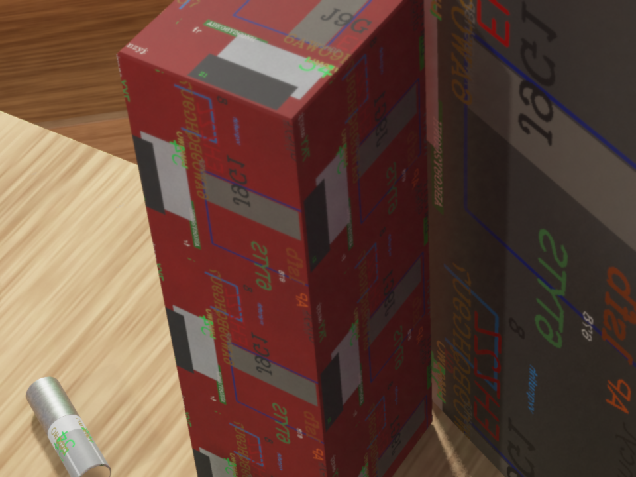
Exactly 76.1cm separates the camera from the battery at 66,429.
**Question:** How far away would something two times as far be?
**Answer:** 152.2cm

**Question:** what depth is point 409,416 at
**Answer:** 74.2cm

